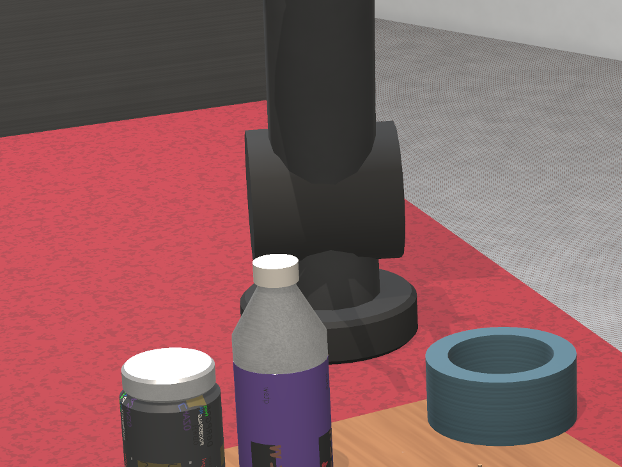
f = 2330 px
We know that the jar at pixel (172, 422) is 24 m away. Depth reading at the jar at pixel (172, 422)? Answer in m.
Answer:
It looks closer to 1.43 m, so I'd double-check that 24 m.
